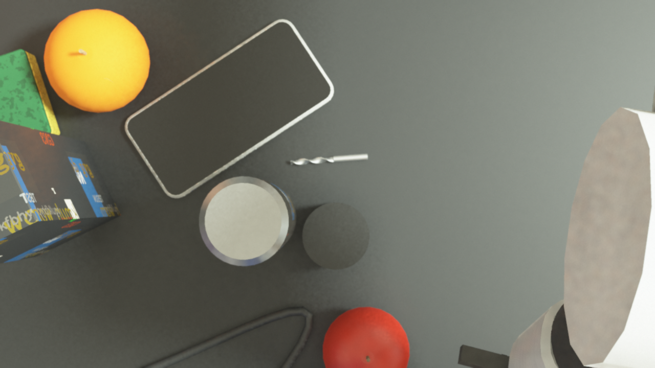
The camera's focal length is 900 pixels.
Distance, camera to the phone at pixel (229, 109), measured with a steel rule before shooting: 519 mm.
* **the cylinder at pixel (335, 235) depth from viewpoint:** 490 mm
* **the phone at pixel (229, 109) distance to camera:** 519 mm
